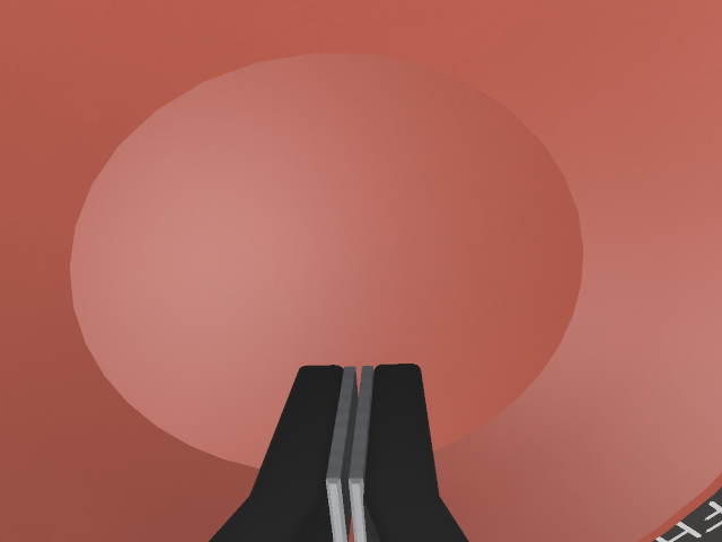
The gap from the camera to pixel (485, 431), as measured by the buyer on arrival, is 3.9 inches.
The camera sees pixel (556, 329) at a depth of 3.5 inches.
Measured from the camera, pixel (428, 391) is 3.7 inches away.
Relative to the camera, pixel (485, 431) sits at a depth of 3.9 inches.
